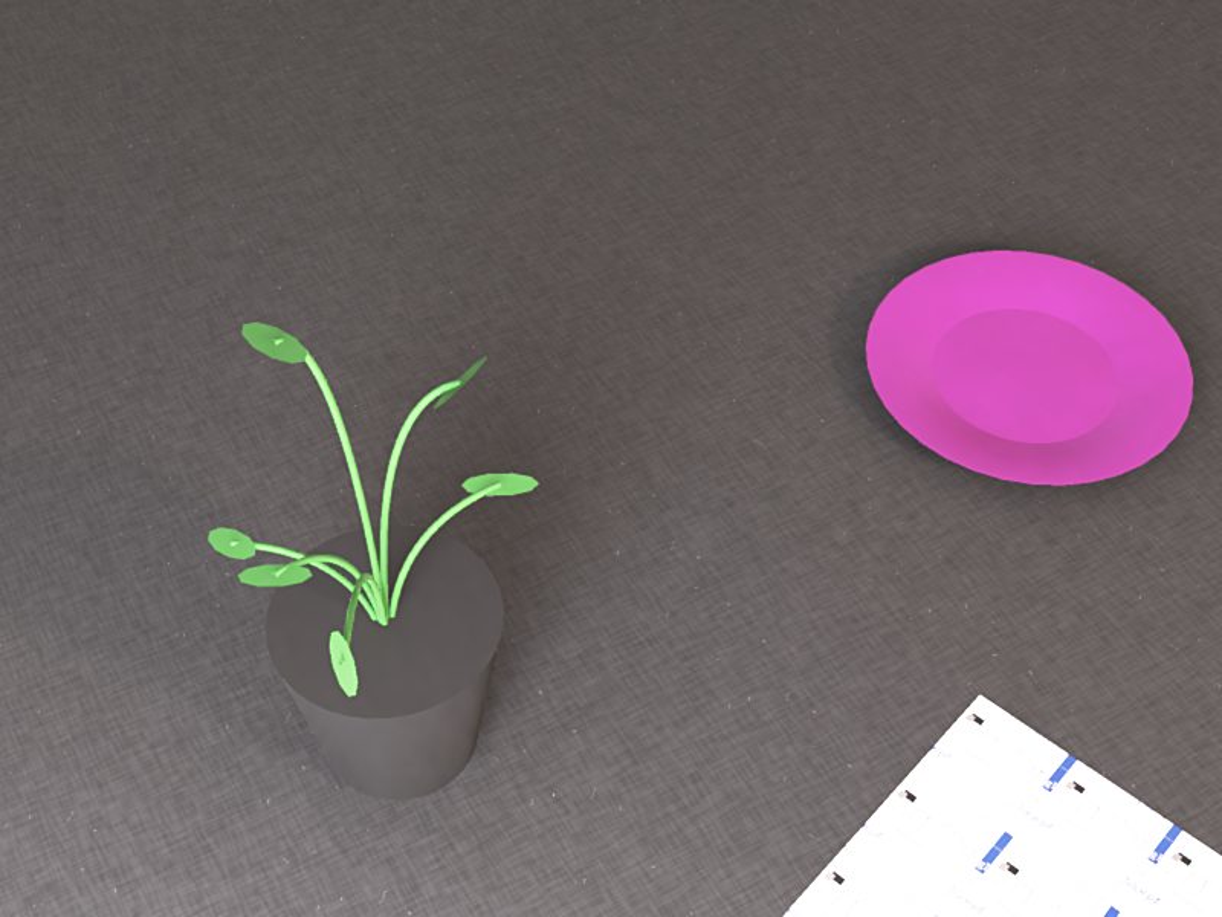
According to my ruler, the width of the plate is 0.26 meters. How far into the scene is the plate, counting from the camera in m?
Approx. 1.5 meters
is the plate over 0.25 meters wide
Yes
